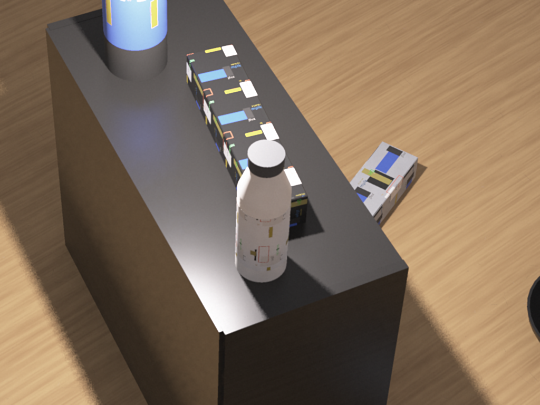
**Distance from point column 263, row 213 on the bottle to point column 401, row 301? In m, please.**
0.19 metres

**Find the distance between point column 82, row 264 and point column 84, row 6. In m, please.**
Just about 0.46 metres.

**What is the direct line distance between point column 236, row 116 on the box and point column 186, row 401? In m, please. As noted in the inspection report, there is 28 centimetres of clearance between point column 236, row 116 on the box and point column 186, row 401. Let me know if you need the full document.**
The answer is 0.28 metres.

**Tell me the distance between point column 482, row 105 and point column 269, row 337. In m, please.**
Straight line: 0.73 metres.

